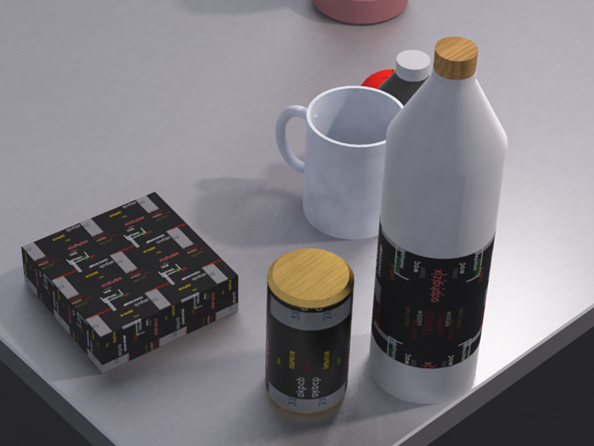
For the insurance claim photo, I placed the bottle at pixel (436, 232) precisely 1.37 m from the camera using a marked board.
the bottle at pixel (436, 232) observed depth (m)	1.37
